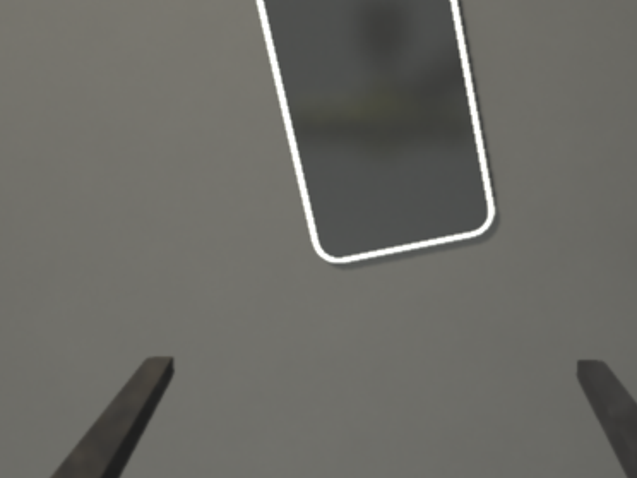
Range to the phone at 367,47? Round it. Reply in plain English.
Somewhere near 34 centimeters.
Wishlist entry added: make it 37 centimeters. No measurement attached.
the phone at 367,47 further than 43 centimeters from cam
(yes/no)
no
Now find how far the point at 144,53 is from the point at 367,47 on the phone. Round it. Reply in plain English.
roughly 9 centimeters
